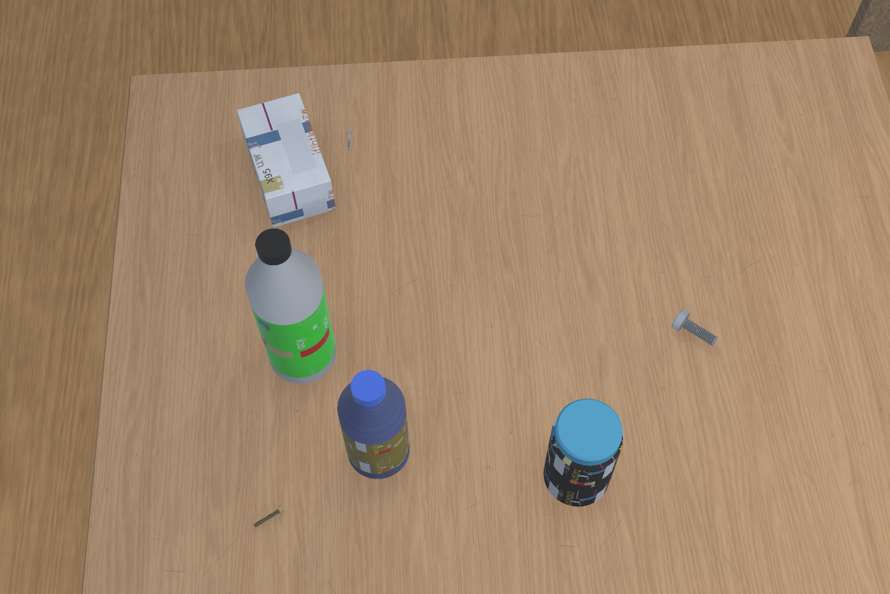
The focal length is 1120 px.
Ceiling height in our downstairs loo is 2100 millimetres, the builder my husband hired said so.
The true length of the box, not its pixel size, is 137 millimetres.
